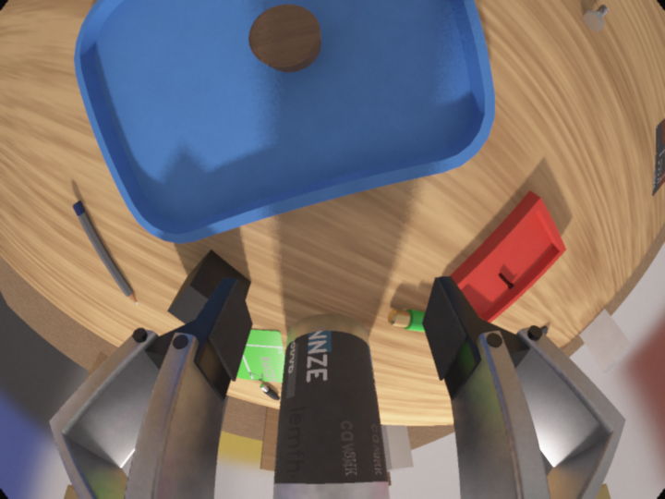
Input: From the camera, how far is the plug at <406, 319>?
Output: 6.3 in
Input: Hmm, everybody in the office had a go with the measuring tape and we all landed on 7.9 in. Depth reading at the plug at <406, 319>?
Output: 7.9 in
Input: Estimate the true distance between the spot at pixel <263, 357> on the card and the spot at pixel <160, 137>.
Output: 9 in
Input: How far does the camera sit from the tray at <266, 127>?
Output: 5 in
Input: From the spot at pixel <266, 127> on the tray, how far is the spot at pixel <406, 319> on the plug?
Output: 6.9 in
